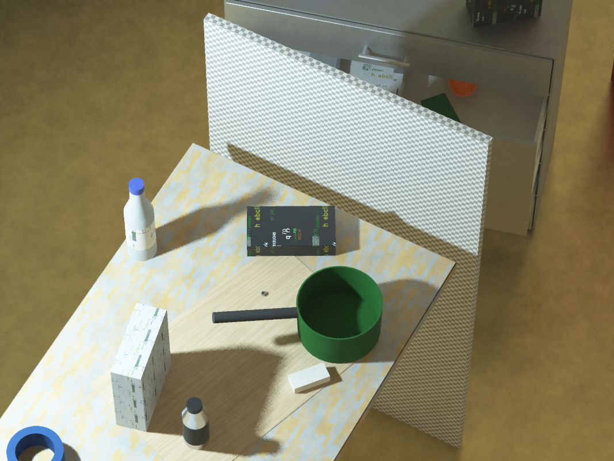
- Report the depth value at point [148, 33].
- Approx. 6.92m.
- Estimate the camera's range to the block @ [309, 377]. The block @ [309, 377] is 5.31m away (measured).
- 5.31m.
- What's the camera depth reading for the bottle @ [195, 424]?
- Approx. 5.16m.
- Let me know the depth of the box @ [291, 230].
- Approx. 5.48m.
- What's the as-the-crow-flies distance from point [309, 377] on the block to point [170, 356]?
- Approx. 0.28m.
